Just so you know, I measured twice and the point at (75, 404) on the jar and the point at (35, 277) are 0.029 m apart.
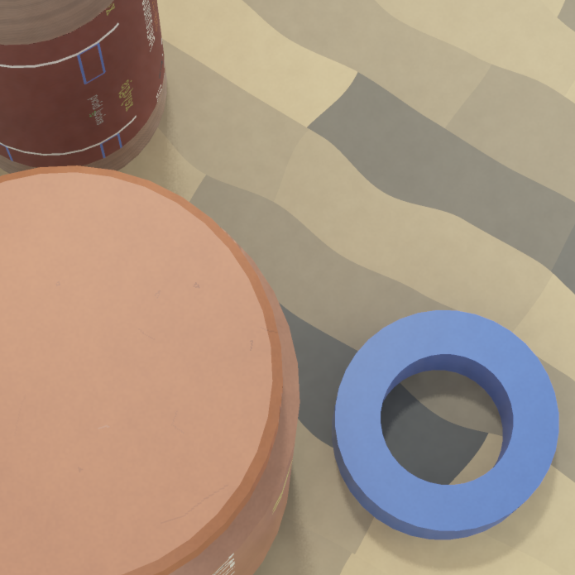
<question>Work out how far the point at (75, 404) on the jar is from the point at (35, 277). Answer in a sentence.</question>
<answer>The vector from the point at (75, 404) on the jar to the point at (35, 277) has a length of 0.029 m.</answer>
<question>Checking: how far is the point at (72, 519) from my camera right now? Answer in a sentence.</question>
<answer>The distance from the camera to the point at (72, 519) is 0.372 m.</answer>
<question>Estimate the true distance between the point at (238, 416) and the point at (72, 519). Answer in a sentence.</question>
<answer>The direct distance between the point at (238, 416) and the point at (72, 519) works out to 0.04 m.</answer>
